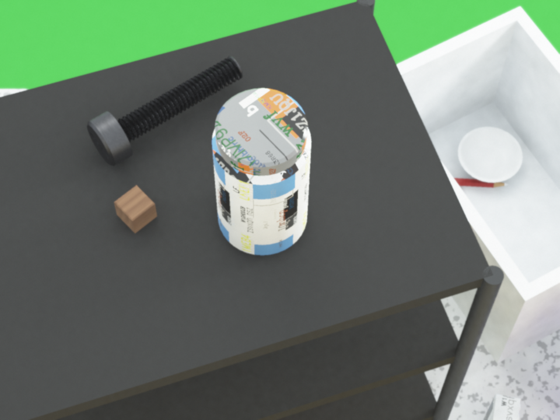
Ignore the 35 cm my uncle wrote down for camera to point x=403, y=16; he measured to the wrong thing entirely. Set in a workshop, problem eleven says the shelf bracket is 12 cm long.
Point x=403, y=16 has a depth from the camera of 259.9 cm.
